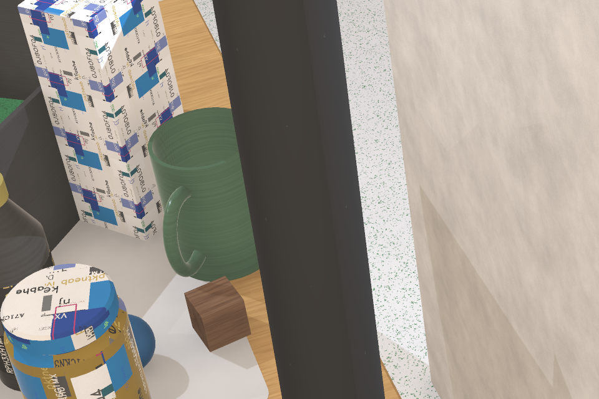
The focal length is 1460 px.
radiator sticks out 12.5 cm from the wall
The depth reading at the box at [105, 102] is 102.6 cm.
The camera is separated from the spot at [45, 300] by 83.3 cm.
